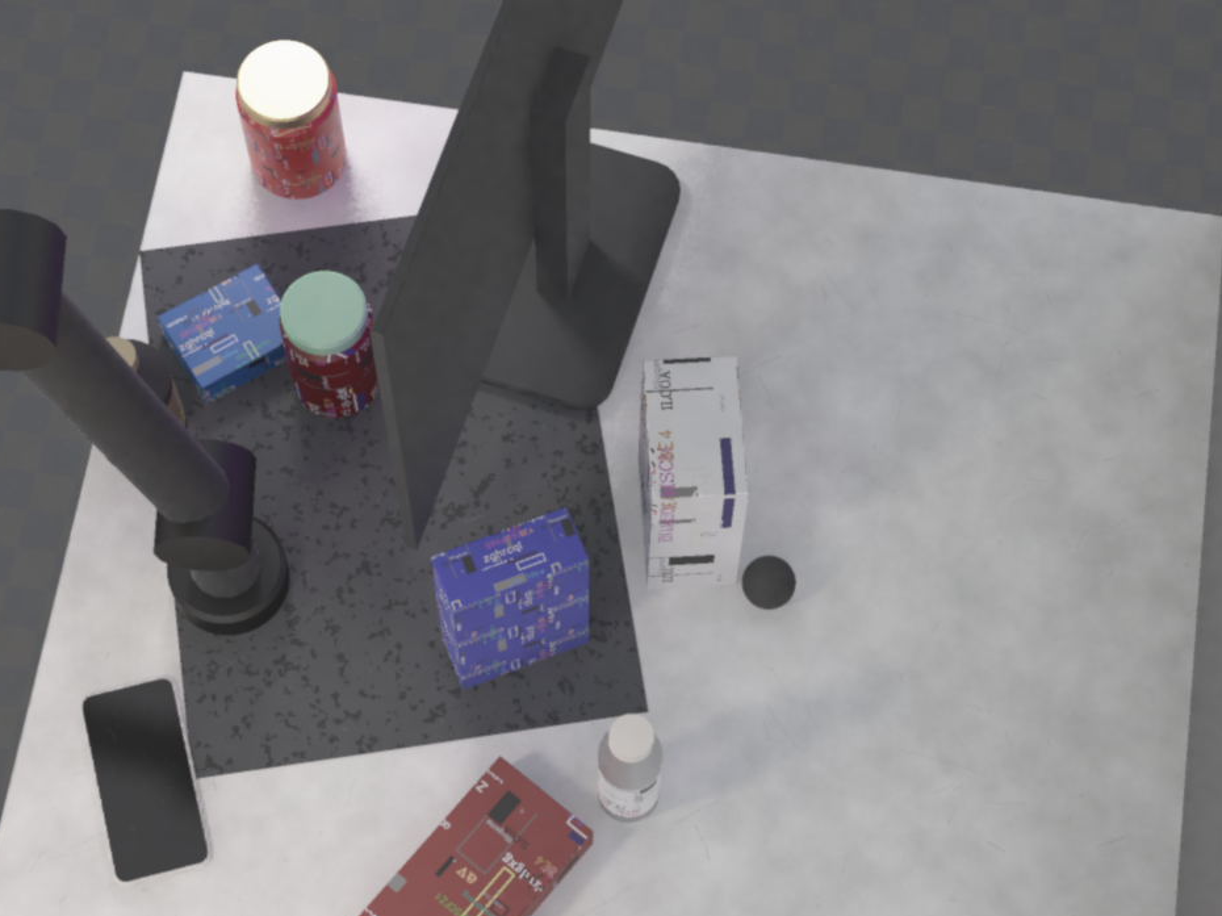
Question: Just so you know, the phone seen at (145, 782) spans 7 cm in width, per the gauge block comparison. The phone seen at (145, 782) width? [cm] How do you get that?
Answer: Physical span ≈ 7.0 cm (from the question)
No estimate is needed, so the answer is 7.0 cm.
